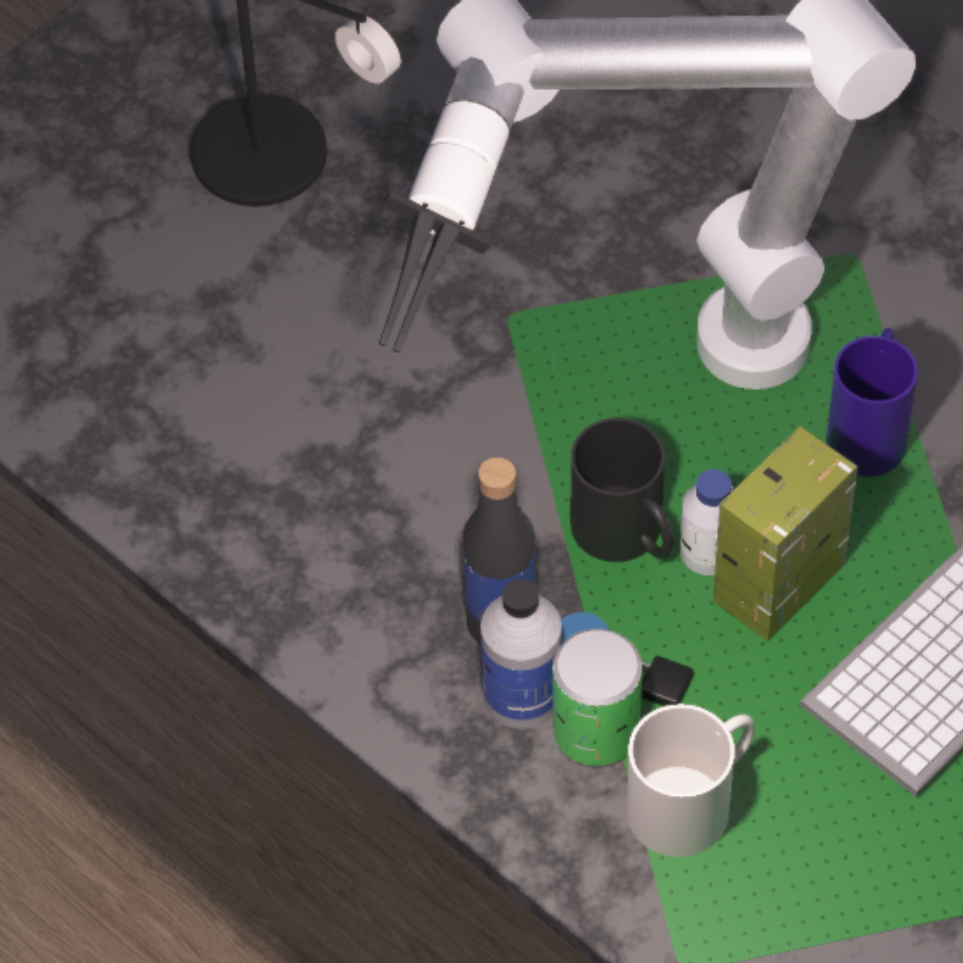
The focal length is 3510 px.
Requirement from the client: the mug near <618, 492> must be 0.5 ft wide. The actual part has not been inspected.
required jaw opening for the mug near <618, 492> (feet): 0.3
